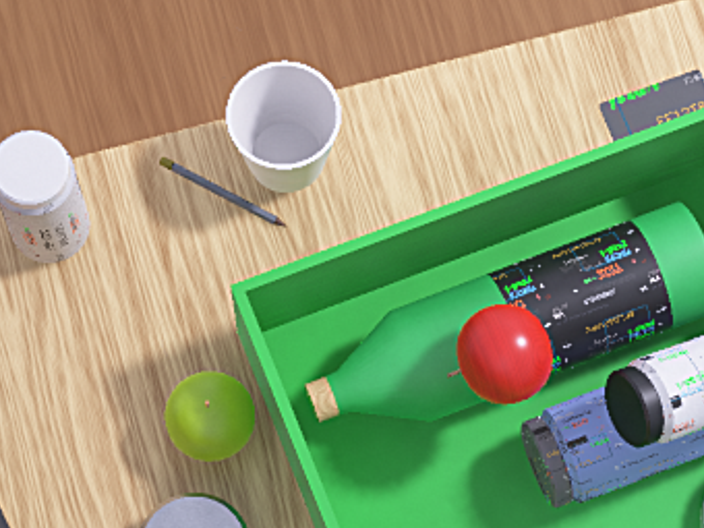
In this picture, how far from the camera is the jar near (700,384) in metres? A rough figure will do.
1.8m or so.
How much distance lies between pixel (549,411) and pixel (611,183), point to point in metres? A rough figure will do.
I get 0.2m.
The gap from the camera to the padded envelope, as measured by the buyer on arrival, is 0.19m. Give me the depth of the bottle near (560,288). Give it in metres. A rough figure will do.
Somewhere near 1.9m.
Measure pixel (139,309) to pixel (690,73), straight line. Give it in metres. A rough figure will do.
roughly 0.5m
